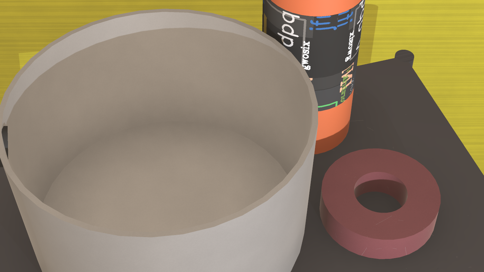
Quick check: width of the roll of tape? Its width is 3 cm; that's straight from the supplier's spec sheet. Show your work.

Actual size = 3.0 cm (from the question)
There's nothing to calculate: the width is 3.0 cm.
